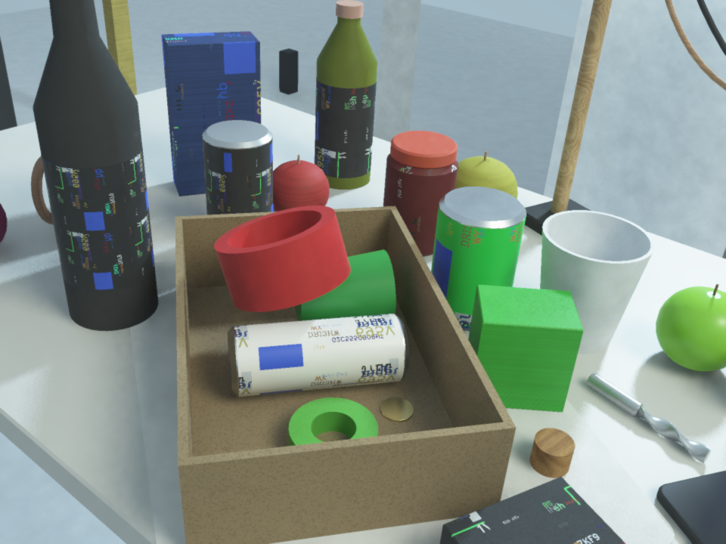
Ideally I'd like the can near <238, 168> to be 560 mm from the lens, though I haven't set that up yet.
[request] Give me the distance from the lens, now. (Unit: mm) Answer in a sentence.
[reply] The camera is separated from the can near <238, 168> by 707 mm.
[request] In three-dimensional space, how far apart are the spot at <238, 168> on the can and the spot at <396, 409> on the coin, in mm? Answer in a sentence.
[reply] In the real scene, the spot at <238, 168> on the can and the spot at <396, 409> on the coin are separated by 279 mm, point to point.
